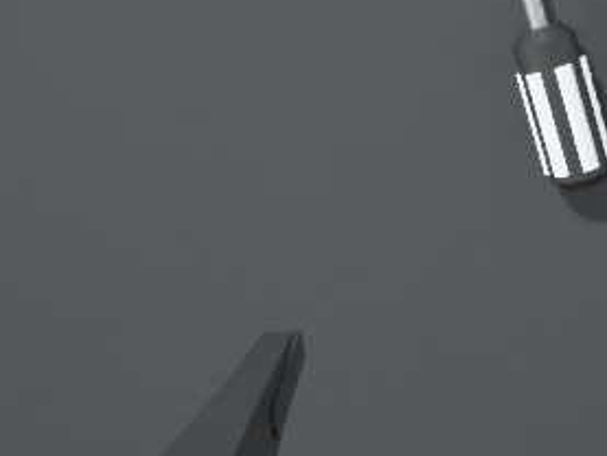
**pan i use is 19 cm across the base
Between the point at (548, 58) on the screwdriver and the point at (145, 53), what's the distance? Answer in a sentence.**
Taking depth into account, the point at (548, 58) on the screwdriver and the point at (145, 53) are 10.6 cm apart.

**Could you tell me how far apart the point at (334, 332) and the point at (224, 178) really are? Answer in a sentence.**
Measured in 3D, the distance from the point at (334, 332) to the point at (224, 178) is 5.1 cm.

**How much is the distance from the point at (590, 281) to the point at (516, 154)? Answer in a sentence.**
A straight line from the point at (590, 281) to the point at (516, 154) would be 4.1 cm long.

